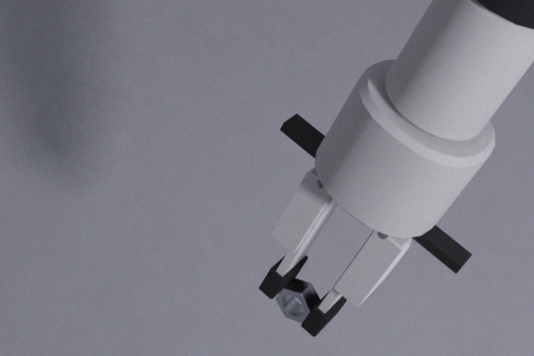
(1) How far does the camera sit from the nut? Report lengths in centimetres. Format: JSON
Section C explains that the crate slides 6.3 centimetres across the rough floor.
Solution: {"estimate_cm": 44.5}
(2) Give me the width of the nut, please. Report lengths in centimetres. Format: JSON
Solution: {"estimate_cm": 1.8}
